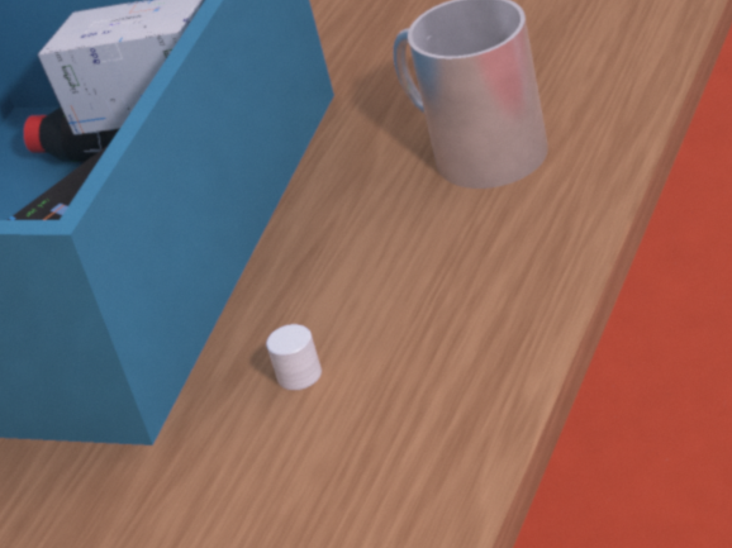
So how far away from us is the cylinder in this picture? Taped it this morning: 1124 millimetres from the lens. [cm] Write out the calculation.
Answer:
Distance from the camera = 112.4 cm (from the question)
Answer: 112.4 cm
